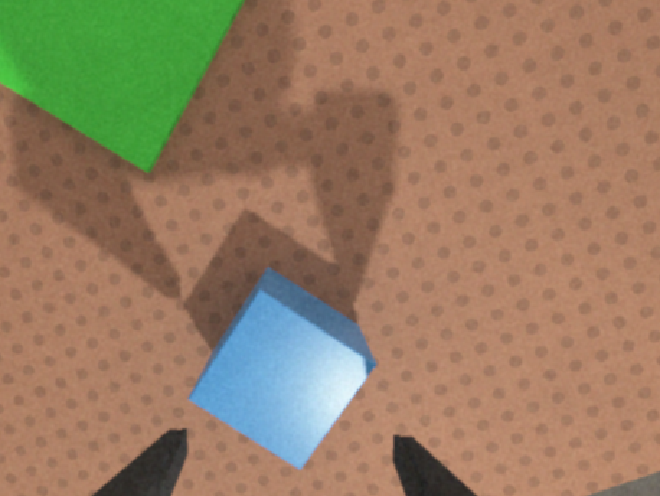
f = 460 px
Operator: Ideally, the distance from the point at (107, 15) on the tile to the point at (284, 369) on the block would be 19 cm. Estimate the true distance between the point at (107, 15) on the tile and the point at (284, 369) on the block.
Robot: roughly 16.3 cm
